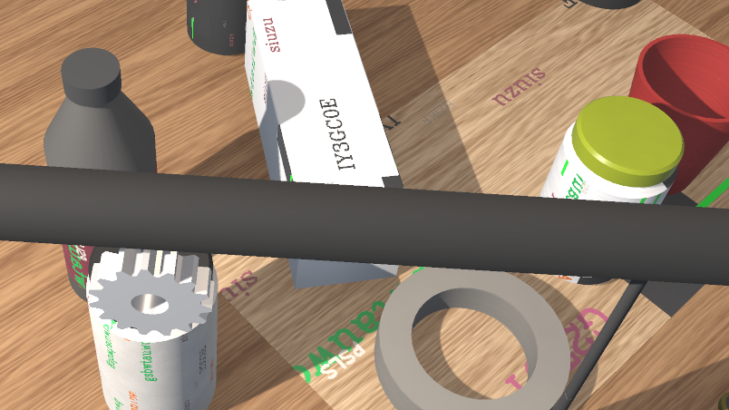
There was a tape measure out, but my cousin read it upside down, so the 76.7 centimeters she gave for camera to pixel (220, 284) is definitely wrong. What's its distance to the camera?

64 centimeters

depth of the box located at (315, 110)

64.7 centimeters

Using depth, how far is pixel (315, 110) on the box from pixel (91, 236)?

45.1 centimeters

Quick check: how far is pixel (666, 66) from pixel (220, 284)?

34.7 centimeters

